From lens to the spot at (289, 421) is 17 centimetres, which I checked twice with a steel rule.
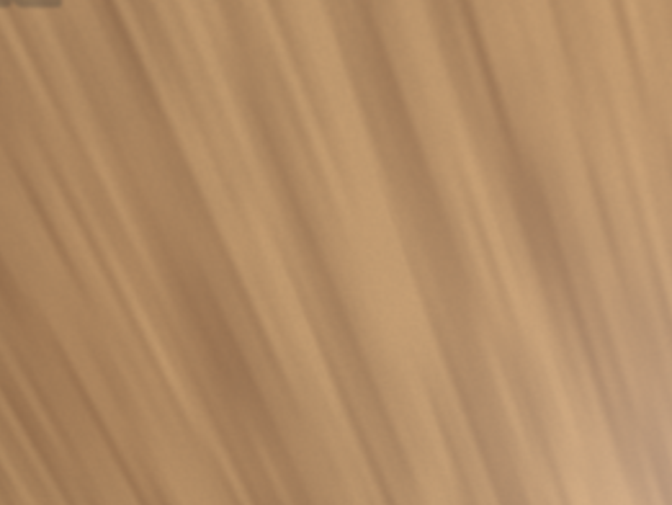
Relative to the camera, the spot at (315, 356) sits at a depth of 16.6 centimetres.
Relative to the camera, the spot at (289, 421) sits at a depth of 17 centimetres.
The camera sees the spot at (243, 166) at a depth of 15.6 centimetres.
